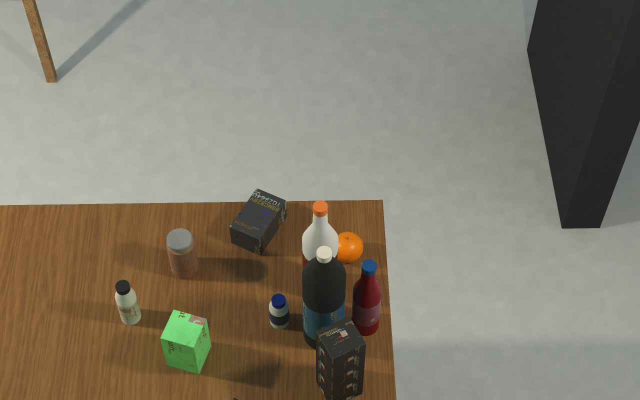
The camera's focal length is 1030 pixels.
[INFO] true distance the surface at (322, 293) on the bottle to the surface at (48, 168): 5.9 ft
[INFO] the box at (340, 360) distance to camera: 6.5 ft
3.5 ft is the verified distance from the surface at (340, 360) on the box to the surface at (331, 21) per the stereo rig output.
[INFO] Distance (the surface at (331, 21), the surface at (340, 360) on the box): 3.5 ft
